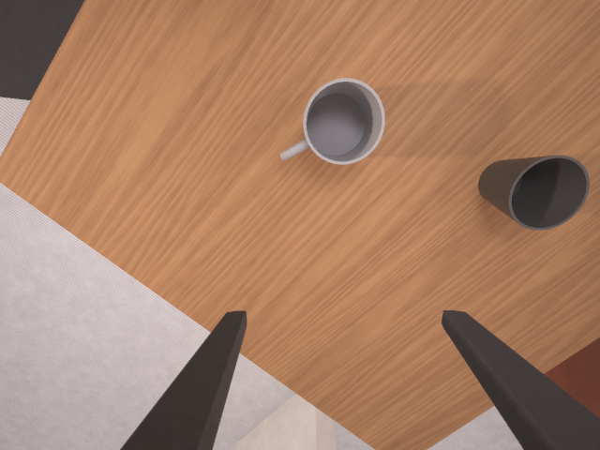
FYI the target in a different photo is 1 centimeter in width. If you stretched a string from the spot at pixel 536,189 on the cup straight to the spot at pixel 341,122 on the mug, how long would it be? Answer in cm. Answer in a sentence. Measured in 3D, the distance from the spot at pixel 536,189 on the cup to the spot at pixel 341,122 on the mug is 26.4 cm.
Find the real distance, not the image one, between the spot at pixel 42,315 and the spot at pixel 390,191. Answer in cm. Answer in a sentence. The vector from the spot at pixel 42,315 to the spot at pixel 390,191 has a length of 176.5 cm.
